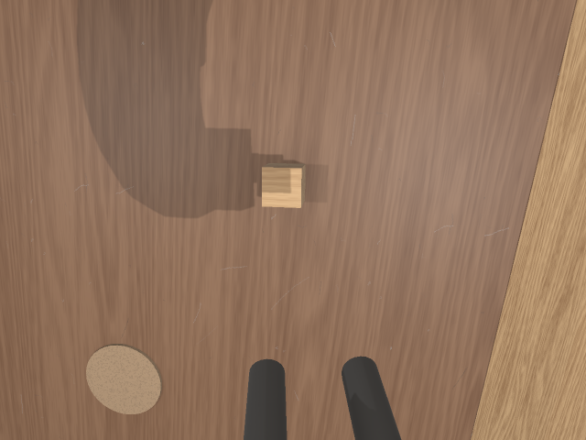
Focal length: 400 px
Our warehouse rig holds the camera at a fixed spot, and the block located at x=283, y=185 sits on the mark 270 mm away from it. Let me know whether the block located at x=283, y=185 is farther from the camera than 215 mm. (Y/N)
Y
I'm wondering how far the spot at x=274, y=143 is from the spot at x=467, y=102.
136 mm
